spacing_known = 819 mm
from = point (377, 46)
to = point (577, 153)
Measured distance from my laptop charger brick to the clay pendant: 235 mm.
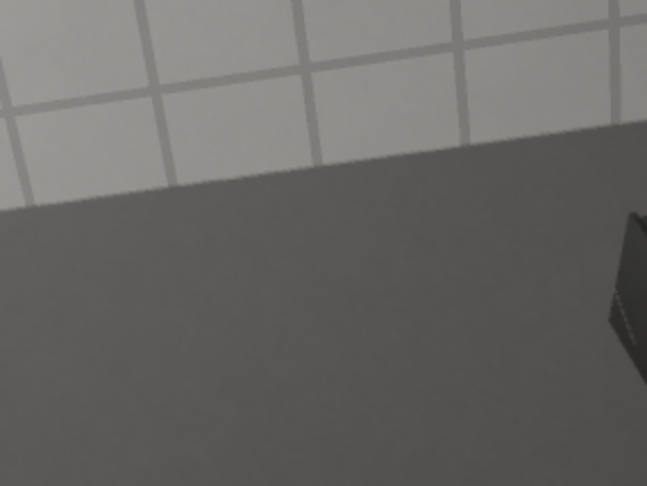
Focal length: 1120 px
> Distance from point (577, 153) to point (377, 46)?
819 mm
